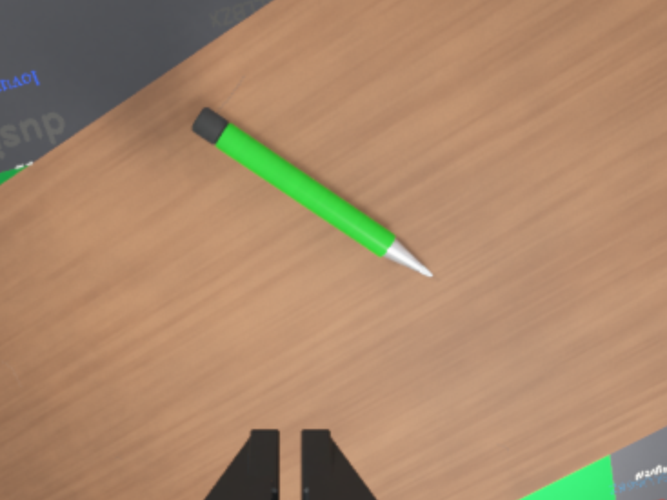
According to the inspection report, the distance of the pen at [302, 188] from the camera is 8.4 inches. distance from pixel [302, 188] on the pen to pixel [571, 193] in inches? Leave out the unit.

3.6

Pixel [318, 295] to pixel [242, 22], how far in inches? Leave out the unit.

3.6

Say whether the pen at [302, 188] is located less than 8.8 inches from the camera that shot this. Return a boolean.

True

